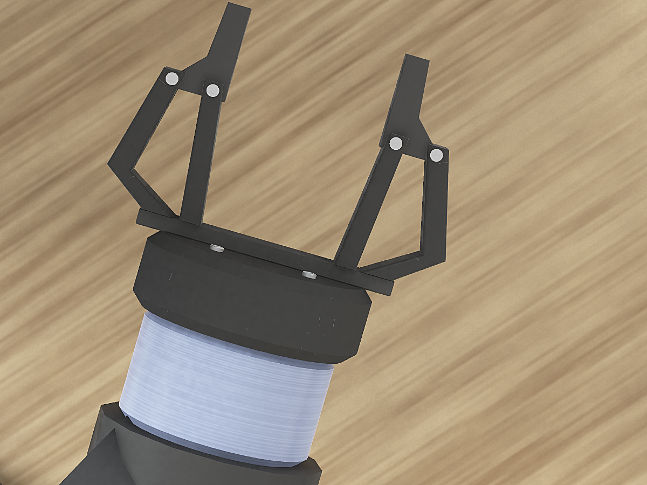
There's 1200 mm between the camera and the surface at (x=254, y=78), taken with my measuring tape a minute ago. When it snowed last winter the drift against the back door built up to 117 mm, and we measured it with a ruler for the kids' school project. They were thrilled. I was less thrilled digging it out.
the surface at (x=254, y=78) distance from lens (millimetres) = 1200
